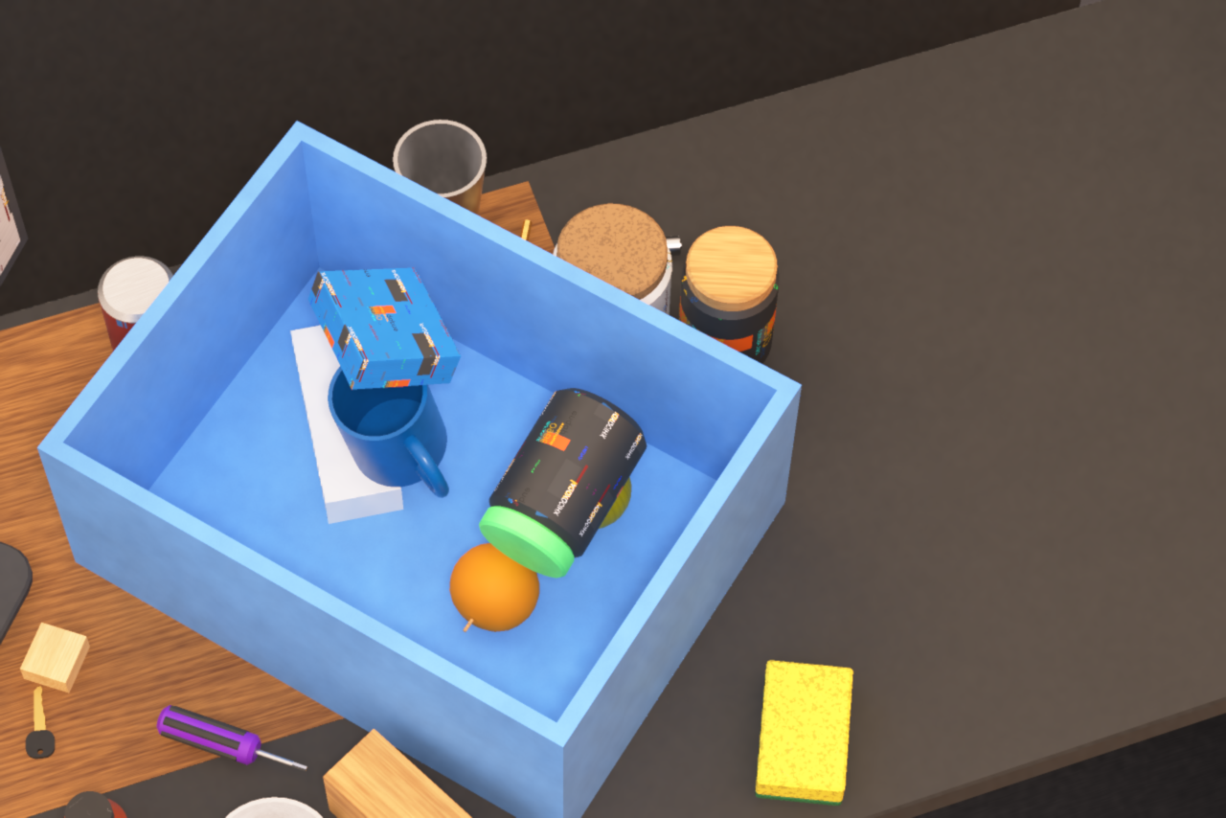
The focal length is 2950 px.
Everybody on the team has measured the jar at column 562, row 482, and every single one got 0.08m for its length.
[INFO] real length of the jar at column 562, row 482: 0.08m.
